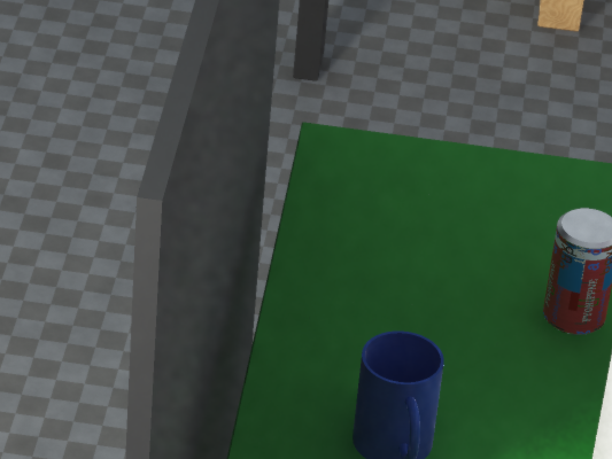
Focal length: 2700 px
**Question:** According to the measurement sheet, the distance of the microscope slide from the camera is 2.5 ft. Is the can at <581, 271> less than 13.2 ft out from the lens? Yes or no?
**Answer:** yes

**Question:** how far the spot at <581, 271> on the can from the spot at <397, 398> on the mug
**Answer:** roughly 0.9 ft

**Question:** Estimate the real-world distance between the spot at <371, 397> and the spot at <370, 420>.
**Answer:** roughly 0.1 ft

